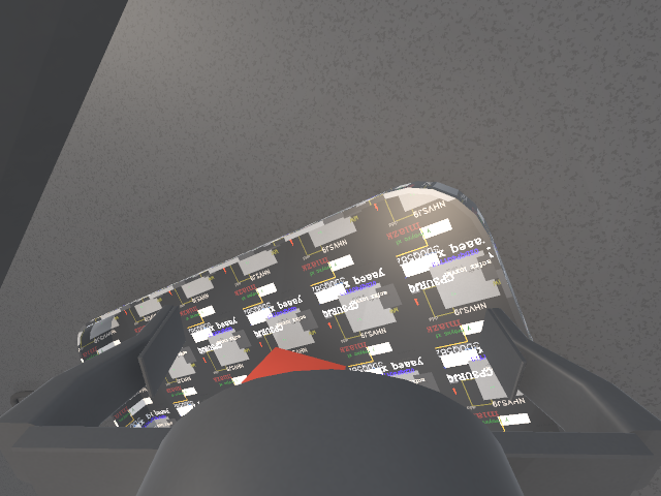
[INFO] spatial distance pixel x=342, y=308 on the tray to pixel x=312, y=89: 4.9 inches
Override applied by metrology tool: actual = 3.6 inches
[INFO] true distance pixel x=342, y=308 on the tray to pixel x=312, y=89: 3.6 inches
